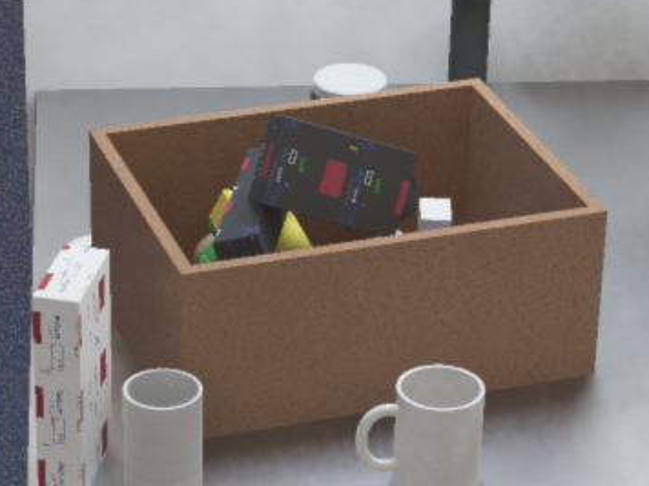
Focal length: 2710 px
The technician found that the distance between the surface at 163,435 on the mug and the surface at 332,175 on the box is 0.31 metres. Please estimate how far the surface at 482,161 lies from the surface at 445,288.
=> 0.29 metres.
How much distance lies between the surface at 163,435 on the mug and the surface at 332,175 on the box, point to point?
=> 0.31 metres.
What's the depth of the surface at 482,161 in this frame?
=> 2.71 metres.
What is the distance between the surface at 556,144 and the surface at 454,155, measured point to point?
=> 0.28 metres.
